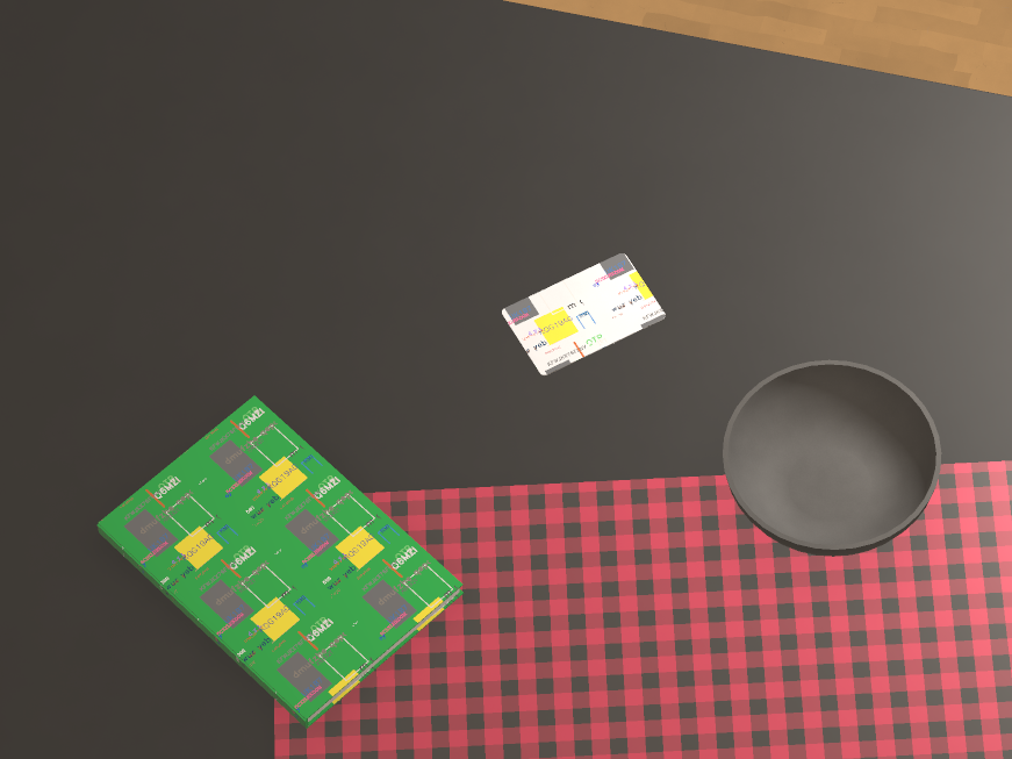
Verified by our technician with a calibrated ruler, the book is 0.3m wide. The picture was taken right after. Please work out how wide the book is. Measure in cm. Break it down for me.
Actual span ~ 30.0 cm, as given
No estimate is needed, so the answer is 30.0 cm.
